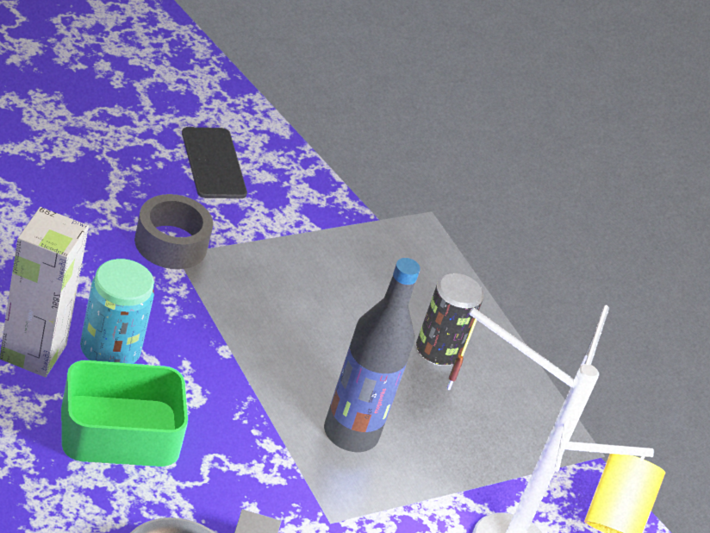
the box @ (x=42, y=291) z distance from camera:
2.4 m.
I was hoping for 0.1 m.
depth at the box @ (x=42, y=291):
2.4 m.
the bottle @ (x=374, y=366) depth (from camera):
2.4 m.
